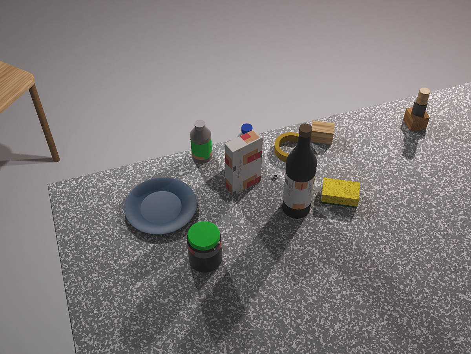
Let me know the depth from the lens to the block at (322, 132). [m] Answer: Approximately 1.74 m.
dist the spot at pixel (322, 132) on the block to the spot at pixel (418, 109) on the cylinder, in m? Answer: Looks like 0.29 m.
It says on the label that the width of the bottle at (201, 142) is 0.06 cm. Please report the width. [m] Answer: 0.06 cm can't be right. It looks like about 0.06 m.
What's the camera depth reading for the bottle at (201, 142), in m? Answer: 1.66 m, roughly.
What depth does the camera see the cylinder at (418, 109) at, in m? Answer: The camera is 1.76 m from the cylinder at (418, 109).
